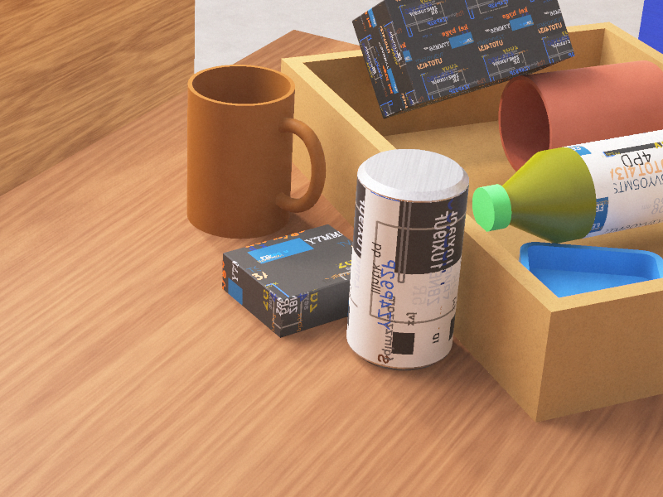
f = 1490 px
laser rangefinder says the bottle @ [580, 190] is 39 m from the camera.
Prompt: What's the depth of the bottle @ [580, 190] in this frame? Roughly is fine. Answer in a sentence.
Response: About 39 inches, going by the photo. Is 39 m a typo?

